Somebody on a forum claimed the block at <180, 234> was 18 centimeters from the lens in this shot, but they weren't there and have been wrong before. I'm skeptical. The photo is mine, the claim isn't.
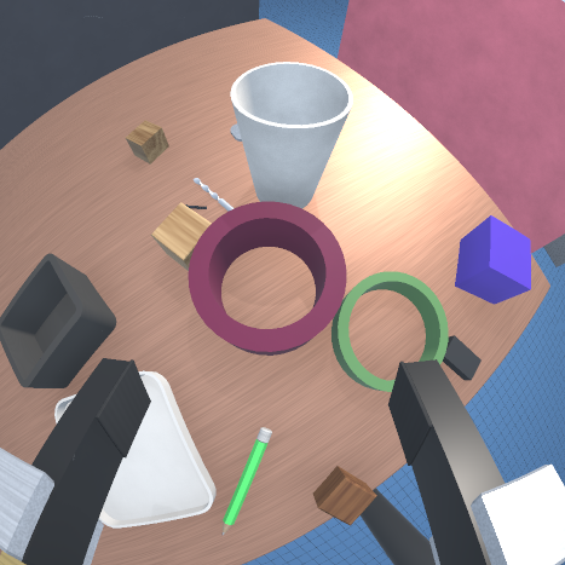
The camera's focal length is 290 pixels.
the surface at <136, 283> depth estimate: 23 centimeters.
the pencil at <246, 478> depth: 18 centimeters.
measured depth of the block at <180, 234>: 20 centimeters.
